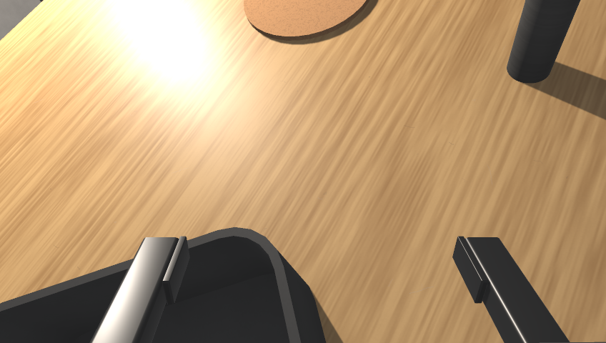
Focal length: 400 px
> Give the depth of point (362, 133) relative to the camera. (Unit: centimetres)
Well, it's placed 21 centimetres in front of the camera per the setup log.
That's given as 21 centimetres.
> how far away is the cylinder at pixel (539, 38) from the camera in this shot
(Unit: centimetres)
That's 17.8 centimetres.
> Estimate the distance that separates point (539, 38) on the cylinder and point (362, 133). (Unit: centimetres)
8.9 centimetres
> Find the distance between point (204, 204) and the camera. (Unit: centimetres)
It's 21.1 centimetres away.
